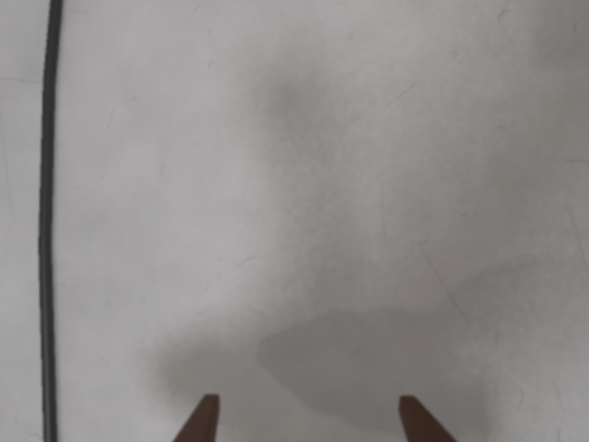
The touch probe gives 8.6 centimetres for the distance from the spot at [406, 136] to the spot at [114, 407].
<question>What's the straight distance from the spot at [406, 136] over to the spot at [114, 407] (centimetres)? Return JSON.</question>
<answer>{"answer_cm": 8.6}</answer>
